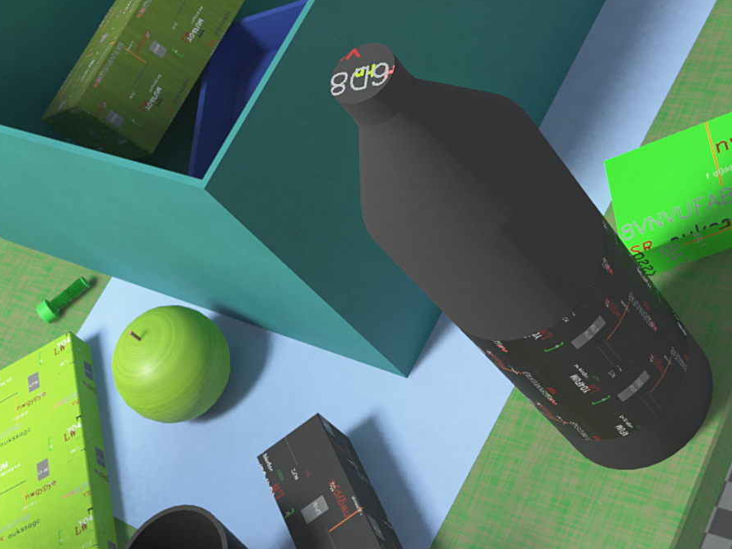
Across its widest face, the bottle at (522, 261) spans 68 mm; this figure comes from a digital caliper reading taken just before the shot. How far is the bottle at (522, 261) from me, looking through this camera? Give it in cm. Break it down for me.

Actual span: about 6.8 cm (given)
Opposite edges: (439, 307), (588, 195)
Span in pixels = sqrt((588 - 439)^2 + (307 - 195)^2) = 186 px
Focal length: about 1620 px
Distance = focal length * actual span / span in pixels = 1620 * 6.8 / 186 = 59.2 cm
